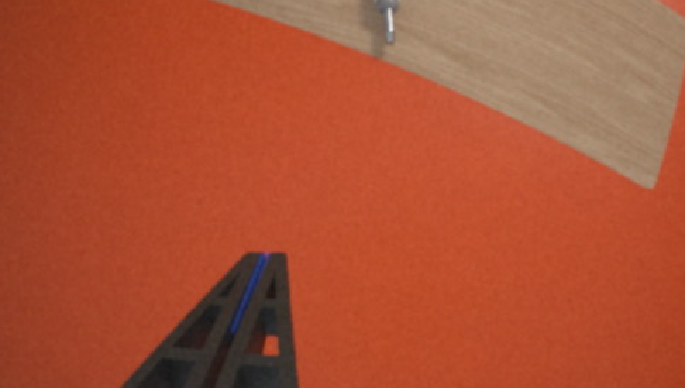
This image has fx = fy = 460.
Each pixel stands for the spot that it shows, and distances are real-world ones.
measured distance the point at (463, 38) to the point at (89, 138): 0.365m
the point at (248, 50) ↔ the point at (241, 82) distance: 0.032m
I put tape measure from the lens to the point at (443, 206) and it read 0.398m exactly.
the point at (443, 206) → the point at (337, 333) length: 0.146m
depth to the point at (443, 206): 0.398m
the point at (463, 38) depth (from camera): 0.418m
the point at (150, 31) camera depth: 0.456m
